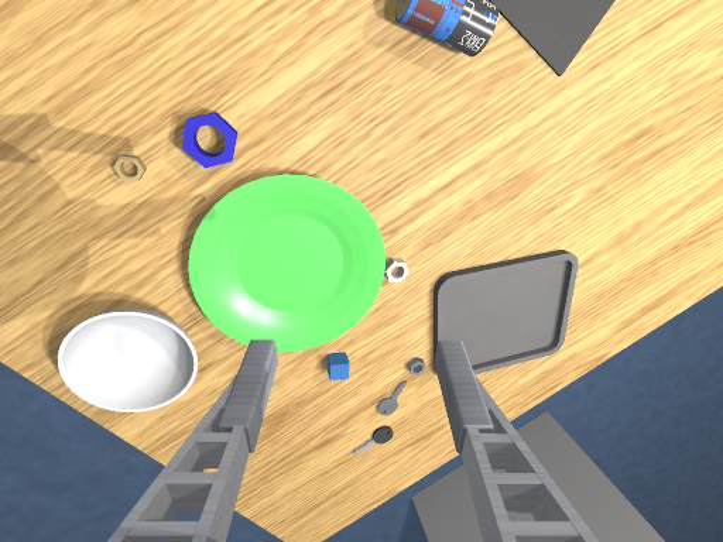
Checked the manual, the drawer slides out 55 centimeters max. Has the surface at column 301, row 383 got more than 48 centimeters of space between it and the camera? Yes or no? No.
